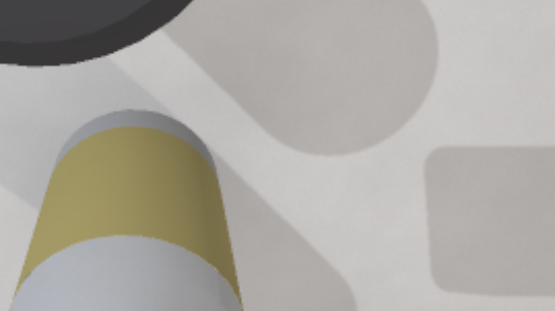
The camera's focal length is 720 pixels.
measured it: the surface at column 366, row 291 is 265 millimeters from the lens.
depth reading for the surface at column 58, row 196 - 180 millimeters.
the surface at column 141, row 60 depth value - 218 millimeters.
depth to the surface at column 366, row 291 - 265 millimeters.
